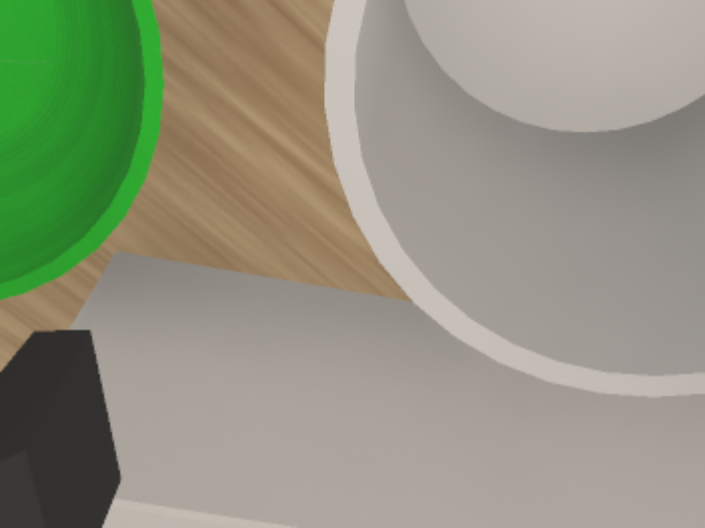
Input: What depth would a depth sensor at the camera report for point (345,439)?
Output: 16.6 cm.
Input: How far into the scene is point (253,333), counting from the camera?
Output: 18.9 cm.
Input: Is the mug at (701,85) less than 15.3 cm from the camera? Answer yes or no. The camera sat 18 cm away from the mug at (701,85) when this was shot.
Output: No.
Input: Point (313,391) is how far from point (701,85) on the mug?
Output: 8.7 cm.
